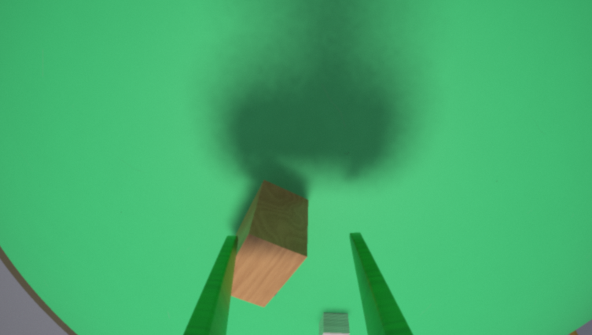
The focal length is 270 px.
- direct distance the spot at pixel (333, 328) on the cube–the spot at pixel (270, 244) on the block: 183 mm.
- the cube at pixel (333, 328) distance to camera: 259 mm.
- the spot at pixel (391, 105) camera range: 165 mm.
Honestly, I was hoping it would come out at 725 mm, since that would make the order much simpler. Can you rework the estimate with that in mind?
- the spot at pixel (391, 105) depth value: 165 mm.
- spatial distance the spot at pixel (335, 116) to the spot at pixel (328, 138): 16 mm.
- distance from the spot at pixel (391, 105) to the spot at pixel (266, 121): 83 mm.
